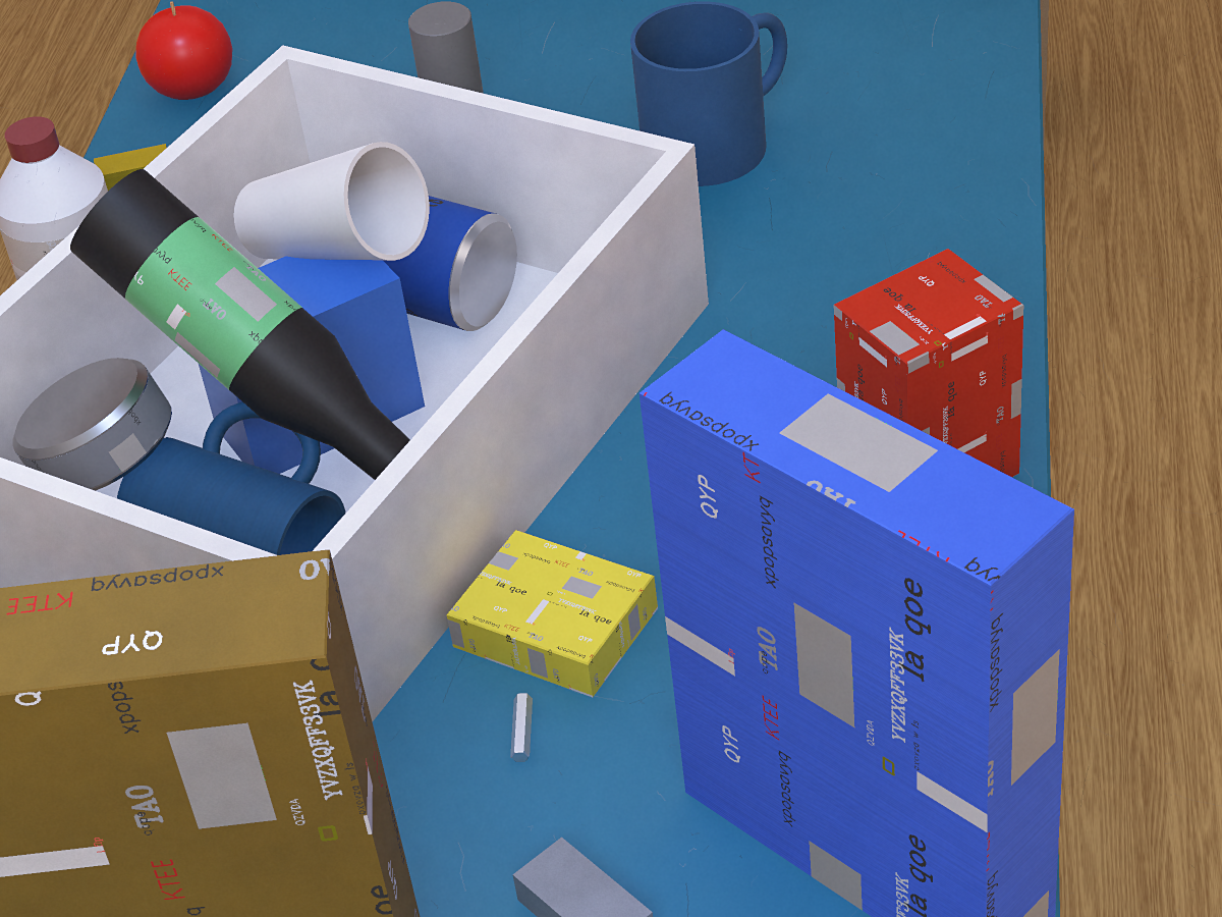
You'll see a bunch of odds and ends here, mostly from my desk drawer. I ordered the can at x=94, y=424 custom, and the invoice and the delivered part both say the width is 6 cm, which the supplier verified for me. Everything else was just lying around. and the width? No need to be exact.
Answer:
6 cm wide.
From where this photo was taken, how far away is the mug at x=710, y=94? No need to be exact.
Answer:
The camera is 111 cm from the mug at x=710, y=94.
